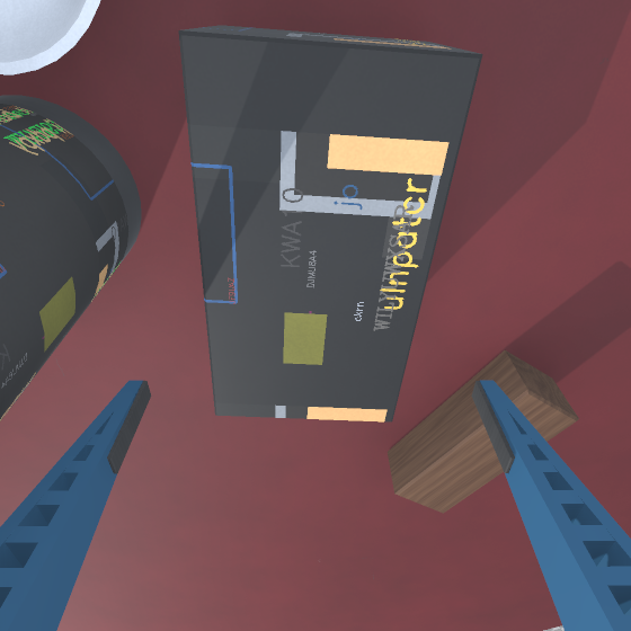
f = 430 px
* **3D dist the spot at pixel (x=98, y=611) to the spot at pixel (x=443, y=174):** 45 centimetres
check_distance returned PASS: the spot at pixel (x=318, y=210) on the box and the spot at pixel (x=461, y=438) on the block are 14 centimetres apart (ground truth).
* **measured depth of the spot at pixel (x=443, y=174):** 10.4 centimetres
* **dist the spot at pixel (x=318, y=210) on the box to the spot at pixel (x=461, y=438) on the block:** 14 centimetres
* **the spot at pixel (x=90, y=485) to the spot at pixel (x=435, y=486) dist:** 17 centimetres
